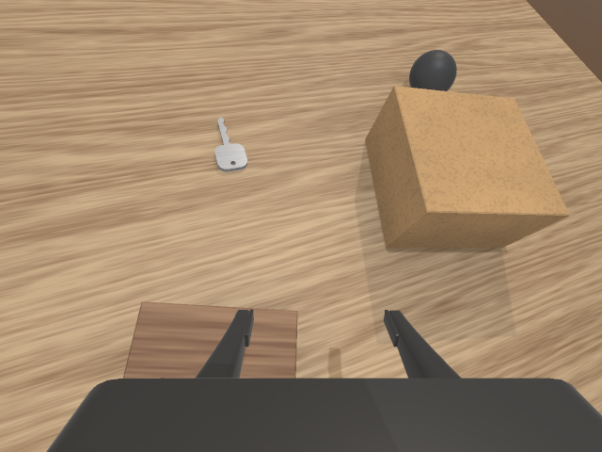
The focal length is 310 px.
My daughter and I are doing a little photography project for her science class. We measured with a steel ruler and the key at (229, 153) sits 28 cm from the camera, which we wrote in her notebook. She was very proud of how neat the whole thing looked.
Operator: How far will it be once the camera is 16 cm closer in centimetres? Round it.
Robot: 12 cm.
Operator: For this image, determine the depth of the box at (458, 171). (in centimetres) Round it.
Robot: 23 cm.
